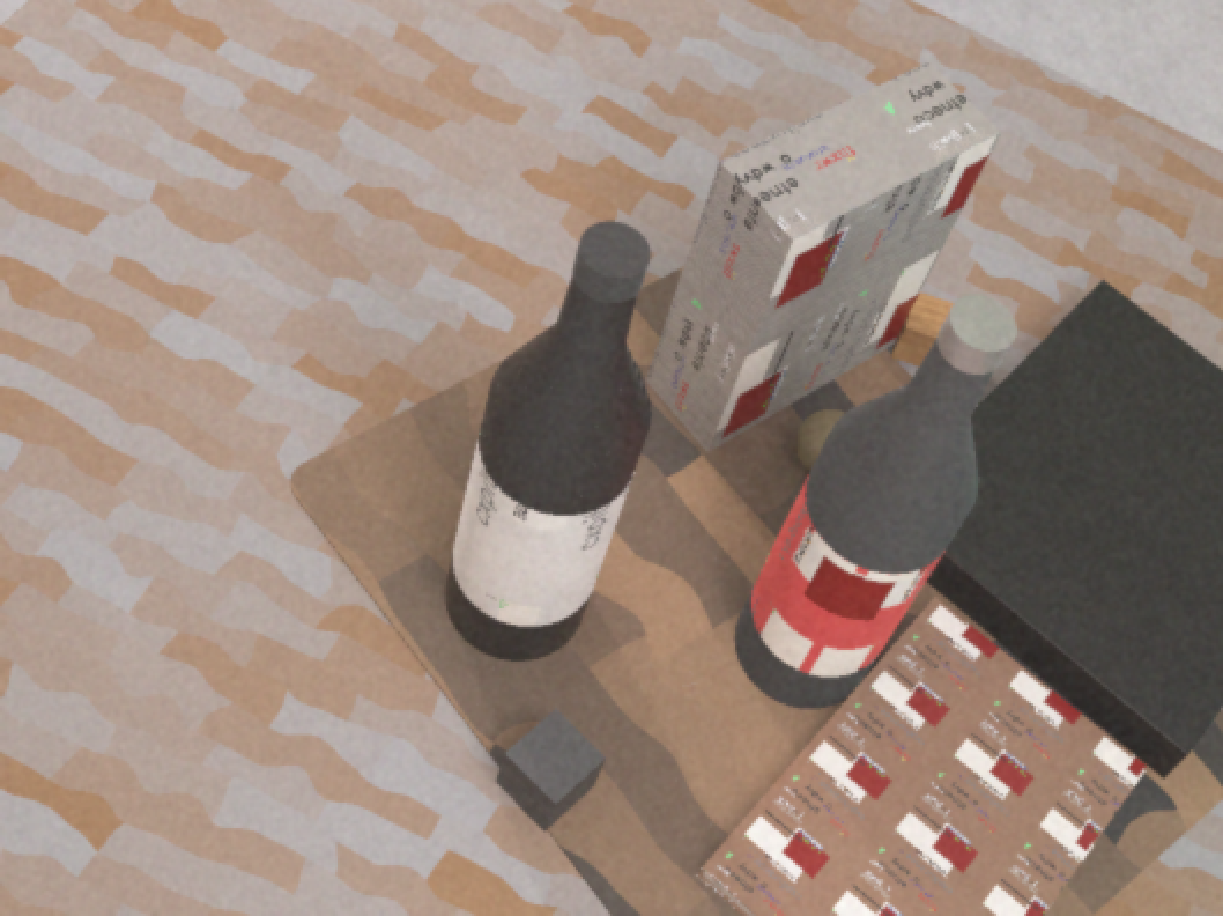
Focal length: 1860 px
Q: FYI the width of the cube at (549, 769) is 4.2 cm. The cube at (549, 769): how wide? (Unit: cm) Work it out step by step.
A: True size = 4.2 cm (your figure)
So the width is 4.2 cm.
